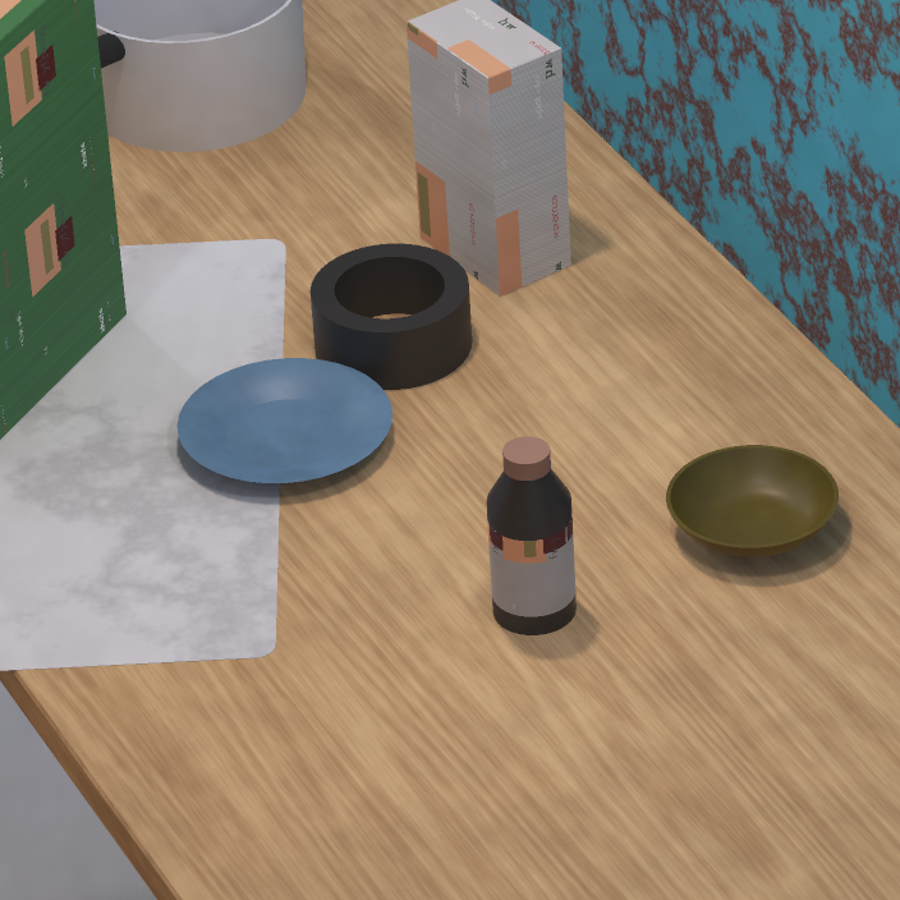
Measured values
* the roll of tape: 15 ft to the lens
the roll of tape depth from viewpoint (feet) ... 15
